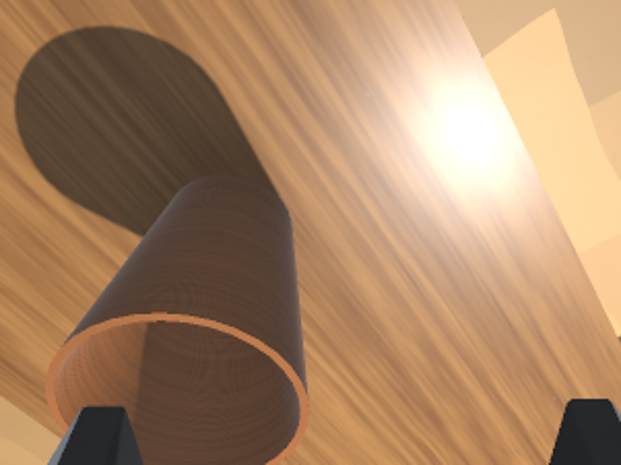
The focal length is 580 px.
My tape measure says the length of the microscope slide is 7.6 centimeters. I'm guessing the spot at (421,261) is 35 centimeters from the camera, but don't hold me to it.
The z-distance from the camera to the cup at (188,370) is 26 centimeters.
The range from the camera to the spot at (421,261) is 29.7 centimeters.
